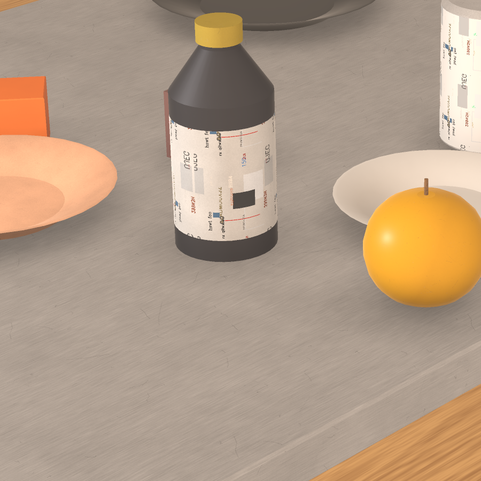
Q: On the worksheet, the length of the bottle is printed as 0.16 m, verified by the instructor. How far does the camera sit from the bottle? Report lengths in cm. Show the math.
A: True span ≈ 16.0 cm, as given
Opposite edges: (217, 12), (228, 261)
Span in pixels = √((228 − 217)² + (261 − 12)²) = 249 px
Focal length ≈ 1960 px
Depth = focal length × true span / span in pixels = 1960 × 16.0 / 249 = 125.9 cm
